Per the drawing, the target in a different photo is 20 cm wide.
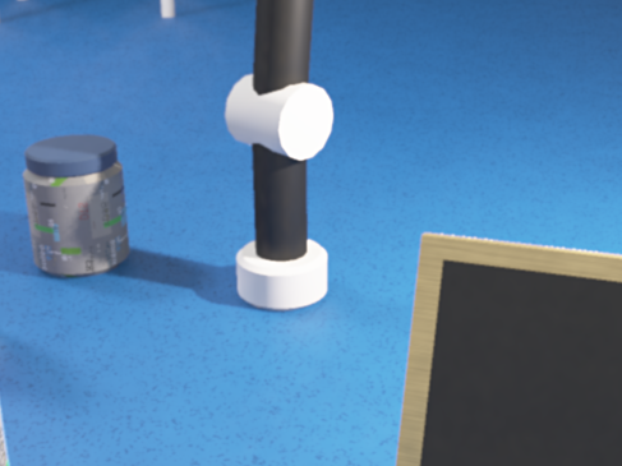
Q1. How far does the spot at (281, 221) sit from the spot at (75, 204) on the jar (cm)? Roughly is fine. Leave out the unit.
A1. 17

